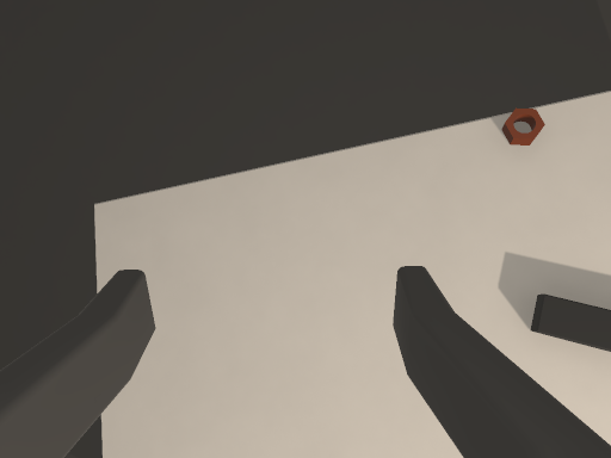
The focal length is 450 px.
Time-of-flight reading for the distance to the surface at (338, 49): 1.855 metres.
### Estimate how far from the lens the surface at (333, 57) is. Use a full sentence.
The camera sees the surface at (333, 57) at a depth of 1.852 metres.

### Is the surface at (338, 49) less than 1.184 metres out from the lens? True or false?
False.

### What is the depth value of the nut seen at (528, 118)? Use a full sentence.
The nut seen at (528, 118) has a depth from the camera of 0.486 metres.

